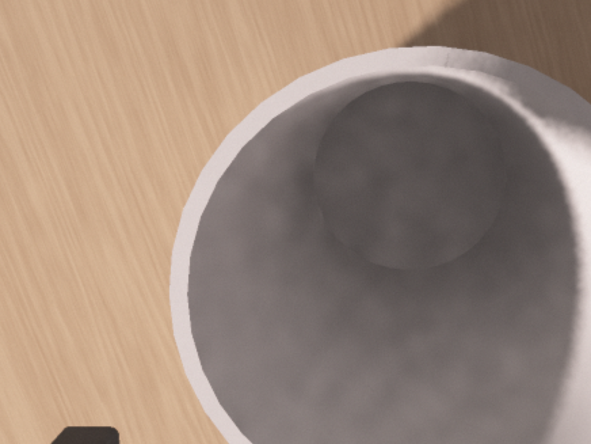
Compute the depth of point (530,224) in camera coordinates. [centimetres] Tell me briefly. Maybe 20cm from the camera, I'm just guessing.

The camera is 21cm from point (530,224).

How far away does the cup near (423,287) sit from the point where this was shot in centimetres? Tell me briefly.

That's 23.4cm.

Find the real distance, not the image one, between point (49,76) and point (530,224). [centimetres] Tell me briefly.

I'd say 13.6cm.

